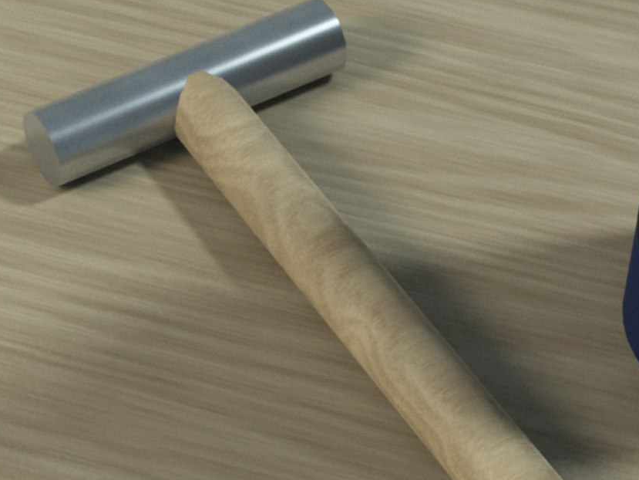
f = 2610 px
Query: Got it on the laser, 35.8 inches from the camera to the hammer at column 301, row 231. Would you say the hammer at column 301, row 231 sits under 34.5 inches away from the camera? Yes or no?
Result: No
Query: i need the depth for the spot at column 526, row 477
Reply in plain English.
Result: The depth is 33 inches.
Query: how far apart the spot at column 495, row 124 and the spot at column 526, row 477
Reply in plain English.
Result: 7.5 inches
